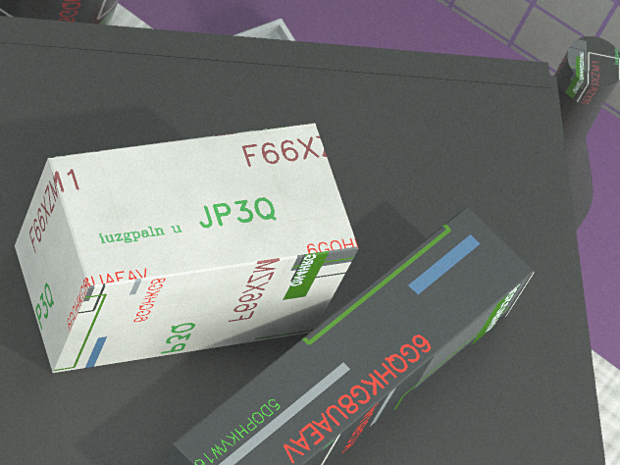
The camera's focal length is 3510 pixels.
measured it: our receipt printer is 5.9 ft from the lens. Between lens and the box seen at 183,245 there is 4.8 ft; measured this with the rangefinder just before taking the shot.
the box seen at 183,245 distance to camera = 4.8 ft
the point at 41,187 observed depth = 4.9 ft
